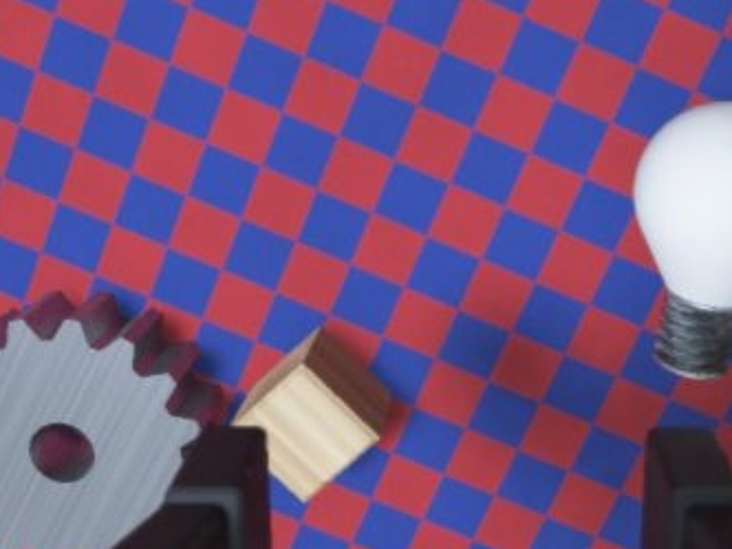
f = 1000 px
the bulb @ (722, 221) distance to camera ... 154 mm.
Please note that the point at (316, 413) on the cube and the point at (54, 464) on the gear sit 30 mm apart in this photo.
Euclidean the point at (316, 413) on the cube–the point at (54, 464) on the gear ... 30 mm.
